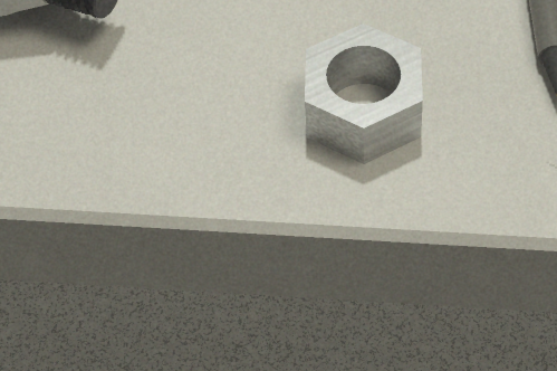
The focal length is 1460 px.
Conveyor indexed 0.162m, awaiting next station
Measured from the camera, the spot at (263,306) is 1.227m away.
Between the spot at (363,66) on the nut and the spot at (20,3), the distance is 0.08m.
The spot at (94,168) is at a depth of 0.326m.
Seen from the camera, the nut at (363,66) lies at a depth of 0.33m.
